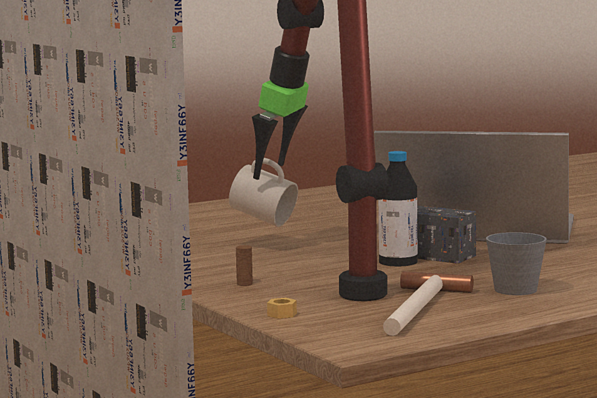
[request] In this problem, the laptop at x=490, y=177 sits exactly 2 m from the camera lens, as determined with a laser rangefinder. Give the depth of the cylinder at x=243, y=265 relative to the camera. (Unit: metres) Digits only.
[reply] 1.8
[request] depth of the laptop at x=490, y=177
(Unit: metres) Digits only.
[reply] 2
